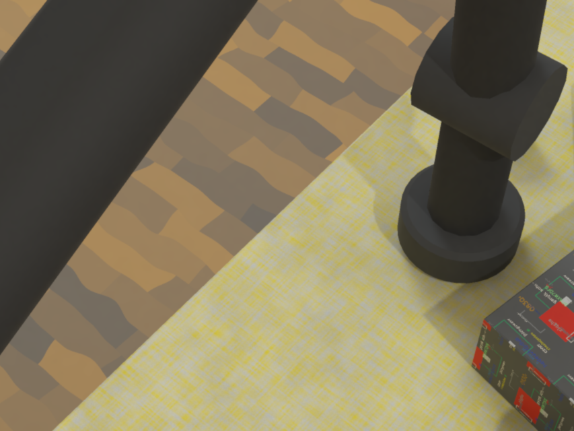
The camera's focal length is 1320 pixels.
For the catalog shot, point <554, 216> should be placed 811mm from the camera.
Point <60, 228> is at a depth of 365mm.
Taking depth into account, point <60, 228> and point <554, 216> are 628mm apart.
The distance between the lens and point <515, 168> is 964mm.
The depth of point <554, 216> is 940mm.
